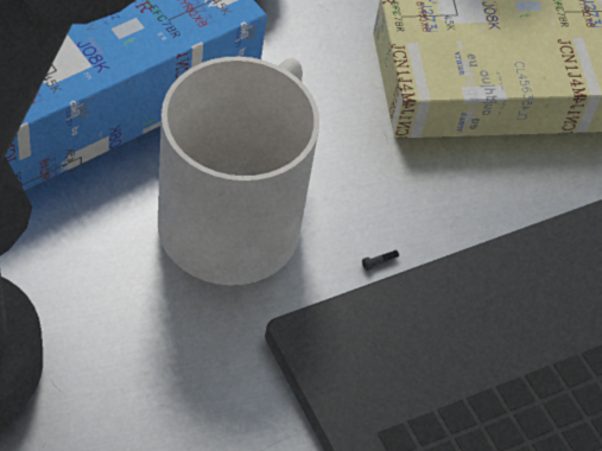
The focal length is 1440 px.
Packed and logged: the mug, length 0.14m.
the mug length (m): 0.14
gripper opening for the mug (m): 0.087
